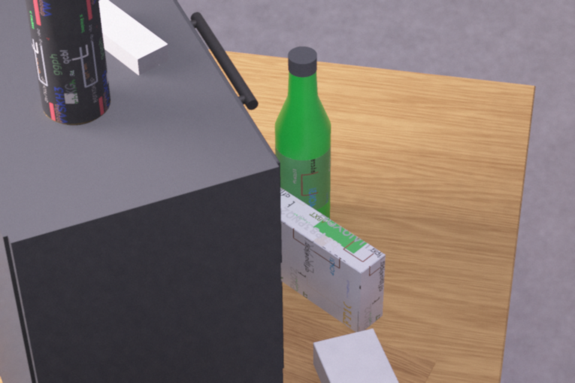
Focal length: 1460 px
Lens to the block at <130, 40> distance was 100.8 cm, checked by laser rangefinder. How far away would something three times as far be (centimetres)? 302.4 cm
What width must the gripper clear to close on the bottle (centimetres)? 5 cm
